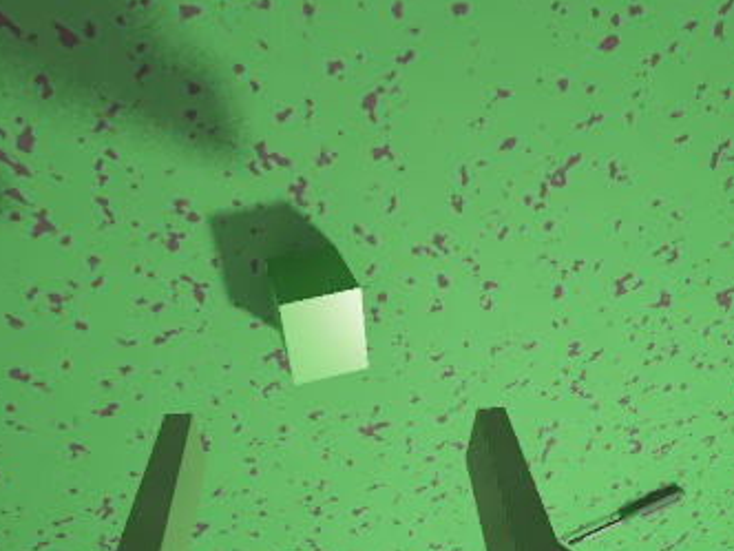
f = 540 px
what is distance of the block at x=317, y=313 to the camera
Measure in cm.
18.3 cm.
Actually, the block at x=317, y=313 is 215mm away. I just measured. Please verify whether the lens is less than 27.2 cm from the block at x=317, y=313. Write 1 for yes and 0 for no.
1
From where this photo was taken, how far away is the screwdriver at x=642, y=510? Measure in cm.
42 cm.
